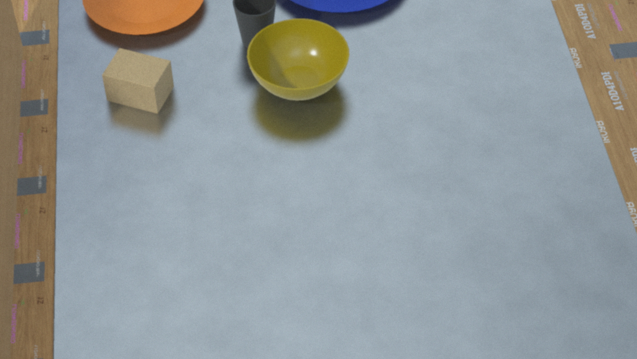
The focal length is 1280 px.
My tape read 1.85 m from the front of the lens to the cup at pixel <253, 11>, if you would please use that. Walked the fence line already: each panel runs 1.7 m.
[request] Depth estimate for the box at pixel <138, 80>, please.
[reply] 1.74 m
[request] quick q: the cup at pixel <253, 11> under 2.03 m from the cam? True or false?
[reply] true
